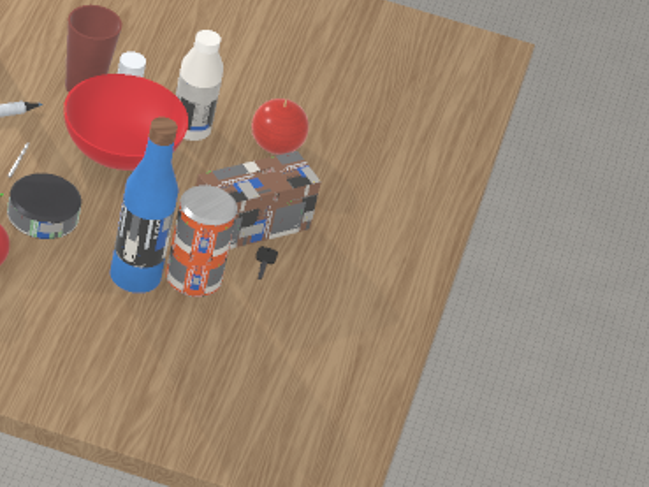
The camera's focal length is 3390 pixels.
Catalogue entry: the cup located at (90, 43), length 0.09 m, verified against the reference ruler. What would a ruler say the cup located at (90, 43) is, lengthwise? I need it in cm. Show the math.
Real span ≈ 9.0 cm, as given
Answer: 9.0 cm
